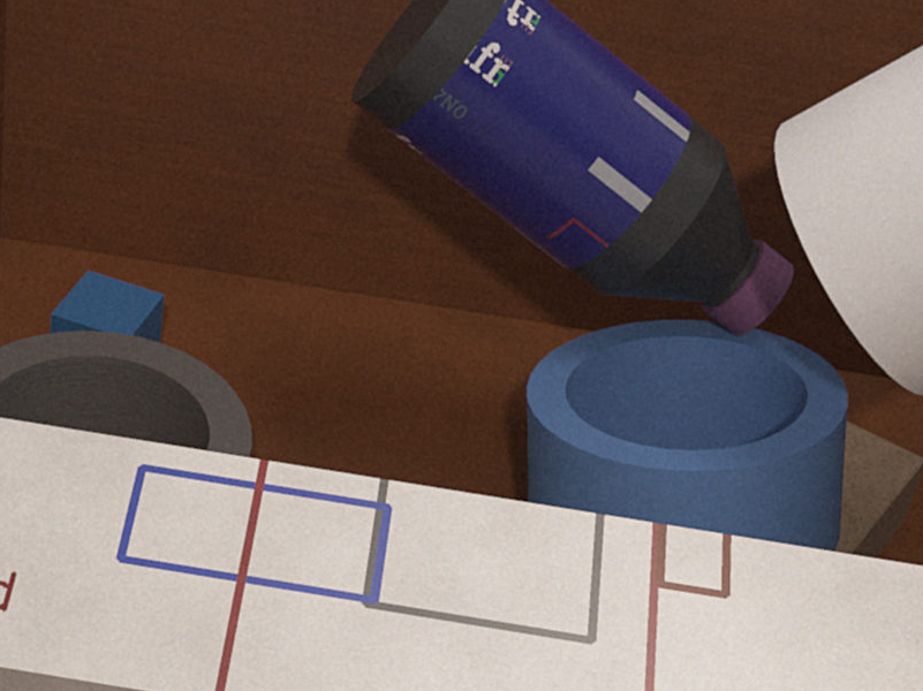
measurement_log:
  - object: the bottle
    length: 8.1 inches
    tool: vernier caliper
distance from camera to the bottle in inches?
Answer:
35.1 inches.
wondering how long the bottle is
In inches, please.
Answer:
8.1 inches.
